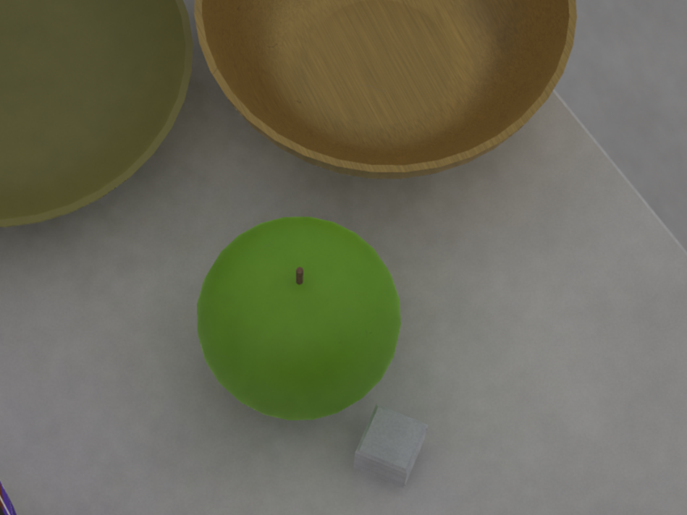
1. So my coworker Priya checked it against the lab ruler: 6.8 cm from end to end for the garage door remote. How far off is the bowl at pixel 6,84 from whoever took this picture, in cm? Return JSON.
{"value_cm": 73.6}
